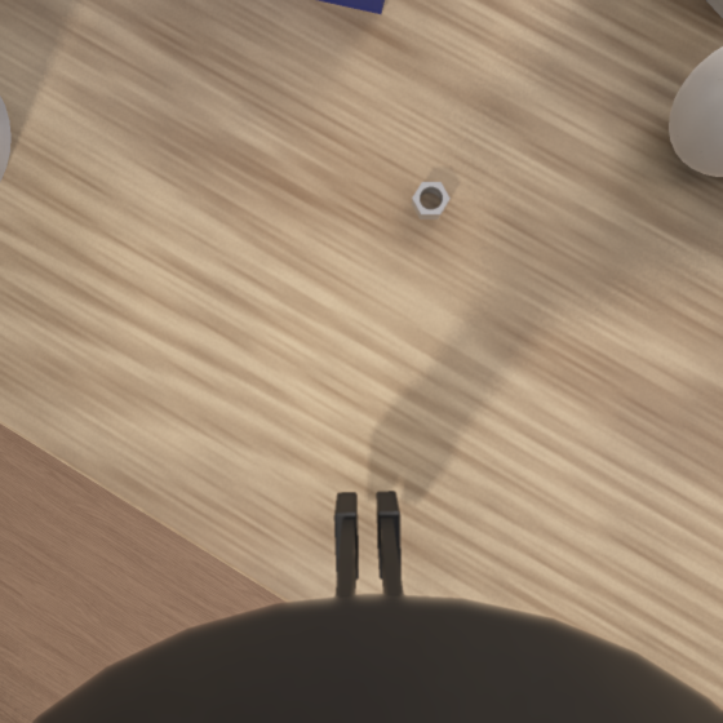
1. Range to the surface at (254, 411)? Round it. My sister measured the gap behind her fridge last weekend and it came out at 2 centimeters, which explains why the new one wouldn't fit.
I'd say 14 centimeters.
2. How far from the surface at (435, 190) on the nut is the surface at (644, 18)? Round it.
I get 8 centimeters.
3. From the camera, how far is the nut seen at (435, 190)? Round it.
About 14 centimeters from the camera.
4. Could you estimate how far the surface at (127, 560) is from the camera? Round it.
Roughly 103 centimeters.
